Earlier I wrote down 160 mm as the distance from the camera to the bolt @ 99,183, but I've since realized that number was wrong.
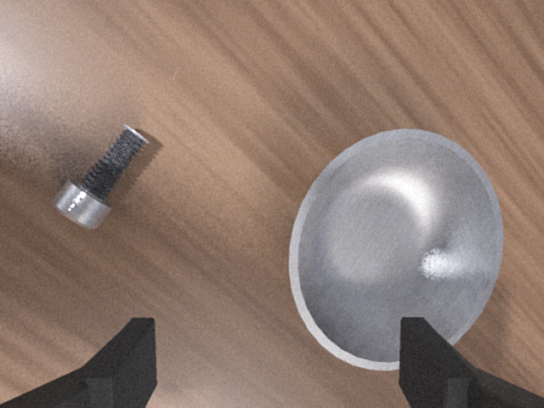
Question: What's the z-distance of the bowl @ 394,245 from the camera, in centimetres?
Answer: 17.6 centimeters

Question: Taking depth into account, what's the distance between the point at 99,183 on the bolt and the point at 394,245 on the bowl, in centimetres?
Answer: 11.2 centimeters

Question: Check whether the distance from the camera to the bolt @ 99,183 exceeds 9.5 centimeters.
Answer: Yes

